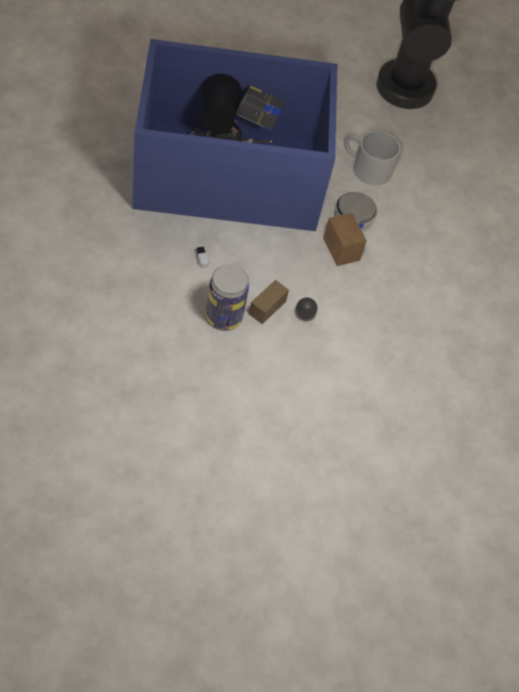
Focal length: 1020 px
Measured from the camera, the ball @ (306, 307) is 1.96 meters away.
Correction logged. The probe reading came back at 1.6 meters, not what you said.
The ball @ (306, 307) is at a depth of 1.6 meters.
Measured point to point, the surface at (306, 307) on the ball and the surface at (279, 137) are 0.39 meters apart.
